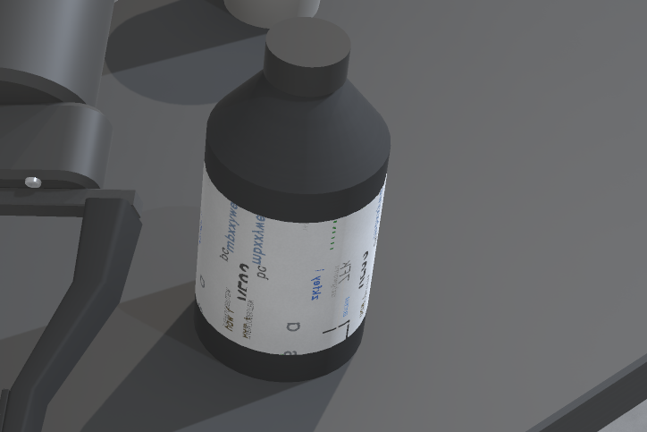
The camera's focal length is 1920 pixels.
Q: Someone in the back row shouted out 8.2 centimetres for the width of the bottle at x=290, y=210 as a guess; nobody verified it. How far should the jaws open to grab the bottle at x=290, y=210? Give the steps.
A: Depth ≈ 70.0 cm
Endpoints: (202, 191), (382, 206)
Span in pixels = √((382 - 202)² + (206 - 191)²) = 181 px
Actual span = depth · span in pixels / focal length = 70.0 · 181 / 1920 = 6.6 cm
